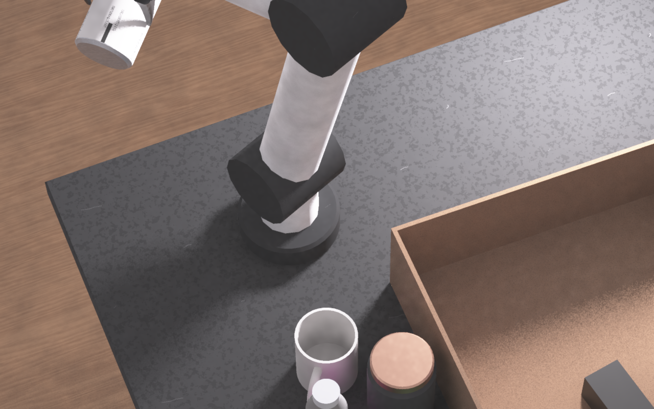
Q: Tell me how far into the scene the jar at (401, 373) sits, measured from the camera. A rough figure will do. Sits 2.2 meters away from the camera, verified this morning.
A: 2.2 meters
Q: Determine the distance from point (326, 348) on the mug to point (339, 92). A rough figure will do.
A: 0.4 meters
